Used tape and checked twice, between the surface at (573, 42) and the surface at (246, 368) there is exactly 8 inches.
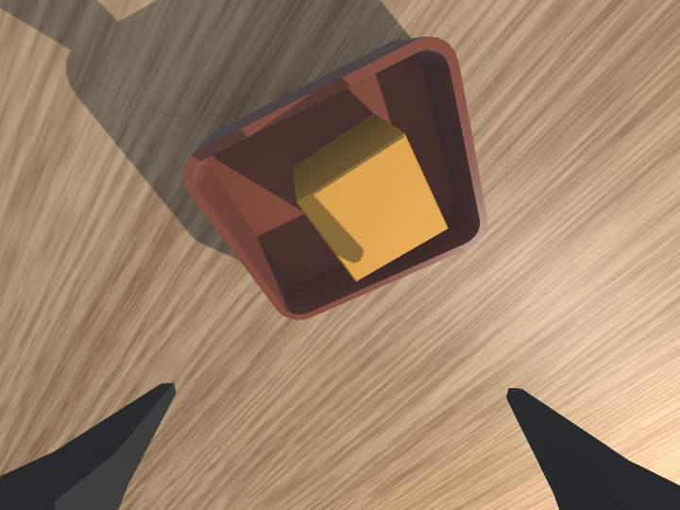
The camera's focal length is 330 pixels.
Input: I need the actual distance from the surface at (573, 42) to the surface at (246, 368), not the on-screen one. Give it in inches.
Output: 8 inches
